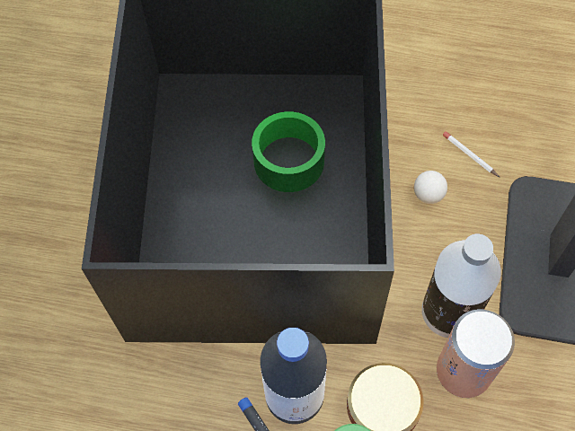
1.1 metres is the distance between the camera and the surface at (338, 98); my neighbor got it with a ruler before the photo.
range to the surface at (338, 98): 1.1 metres
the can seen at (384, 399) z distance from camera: 0.884 metres
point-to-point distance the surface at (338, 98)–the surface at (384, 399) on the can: 0.415 metres
